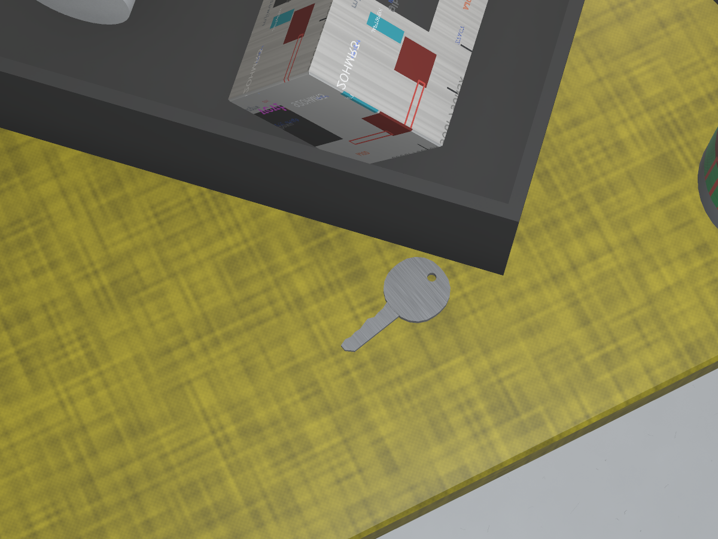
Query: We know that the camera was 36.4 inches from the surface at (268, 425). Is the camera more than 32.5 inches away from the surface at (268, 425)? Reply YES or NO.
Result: YES
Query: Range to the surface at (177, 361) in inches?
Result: 36.8 inches from the camera.
